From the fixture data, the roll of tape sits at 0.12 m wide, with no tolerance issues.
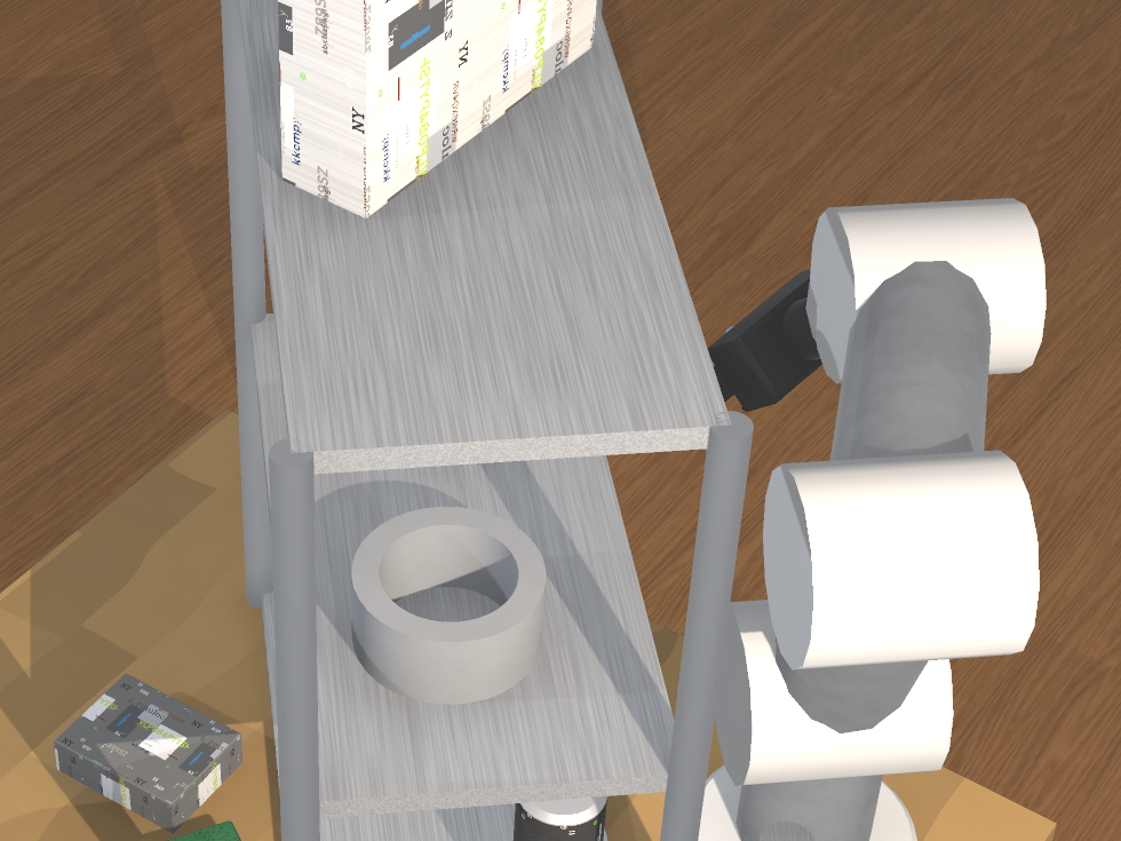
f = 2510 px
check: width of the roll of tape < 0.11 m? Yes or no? no
